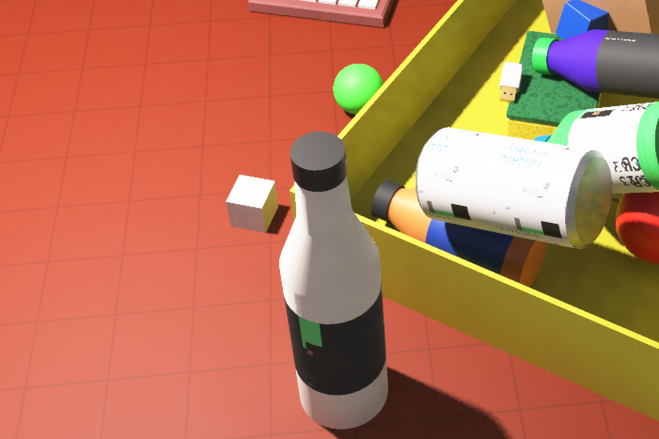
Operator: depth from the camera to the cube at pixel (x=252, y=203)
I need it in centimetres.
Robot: about 87.5 cm
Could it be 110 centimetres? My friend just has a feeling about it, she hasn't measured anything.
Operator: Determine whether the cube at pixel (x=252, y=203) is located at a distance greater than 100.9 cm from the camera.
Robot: no
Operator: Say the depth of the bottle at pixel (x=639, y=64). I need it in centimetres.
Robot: about 89.5 cm
